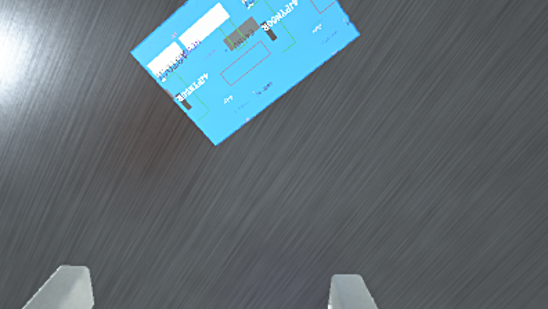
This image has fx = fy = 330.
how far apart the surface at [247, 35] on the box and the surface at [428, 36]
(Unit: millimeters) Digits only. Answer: 99
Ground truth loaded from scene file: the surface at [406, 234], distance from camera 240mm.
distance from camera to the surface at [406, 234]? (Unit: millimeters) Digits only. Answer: 240
